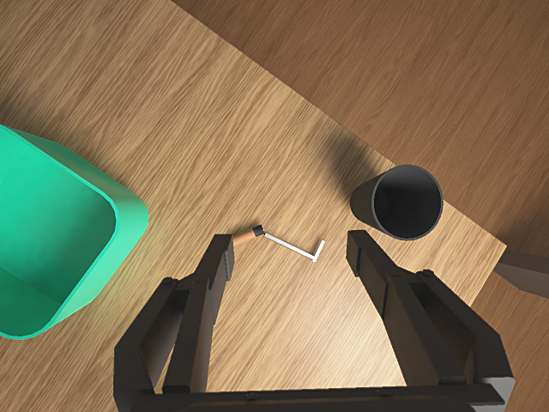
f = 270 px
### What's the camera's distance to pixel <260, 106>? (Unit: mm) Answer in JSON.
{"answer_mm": 402}

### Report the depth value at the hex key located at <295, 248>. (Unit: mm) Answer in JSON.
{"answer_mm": 401}

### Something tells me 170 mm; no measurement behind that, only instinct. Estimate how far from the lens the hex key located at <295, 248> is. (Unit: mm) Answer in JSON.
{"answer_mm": 401}

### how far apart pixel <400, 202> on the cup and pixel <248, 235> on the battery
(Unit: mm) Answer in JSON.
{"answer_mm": 228}

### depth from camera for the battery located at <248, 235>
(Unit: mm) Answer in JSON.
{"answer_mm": 387}

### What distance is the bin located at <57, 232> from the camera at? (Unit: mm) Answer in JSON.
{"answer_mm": 370}

